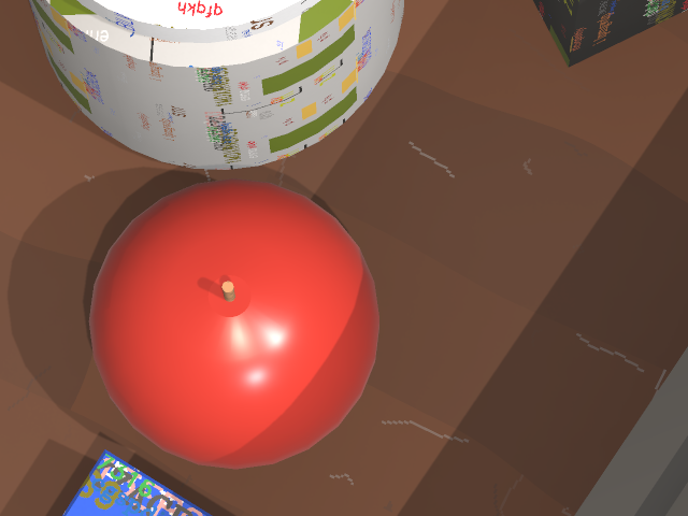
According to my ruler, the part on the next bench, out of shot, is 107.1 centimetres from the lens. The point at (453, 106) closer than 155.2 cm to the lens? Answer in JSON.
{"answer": true}
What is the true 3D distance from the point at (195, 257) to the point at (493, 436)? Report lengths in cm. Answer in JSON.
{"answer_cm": 9.5}
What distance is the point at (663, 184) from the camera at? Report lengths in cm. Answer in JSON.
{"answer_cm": 97.3}
